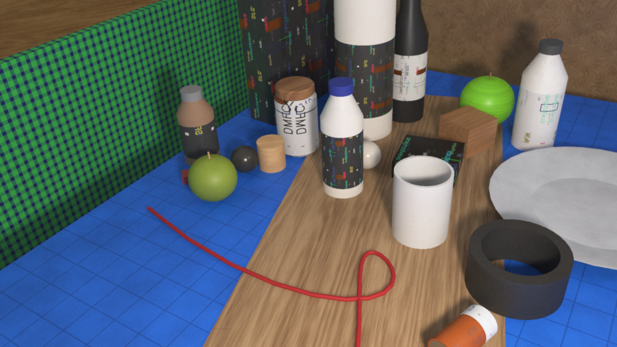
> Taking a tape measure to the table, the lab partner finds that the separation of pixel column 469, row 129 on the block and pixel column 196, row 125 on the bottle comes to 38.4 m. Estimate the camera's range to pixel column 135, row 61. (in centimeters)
Around 103 centimeters
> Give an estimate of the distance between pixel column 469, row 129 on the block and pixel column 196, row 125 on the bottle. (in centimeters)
About 38.4 centimeters, going by the photo. Is 38.4 m a typo?
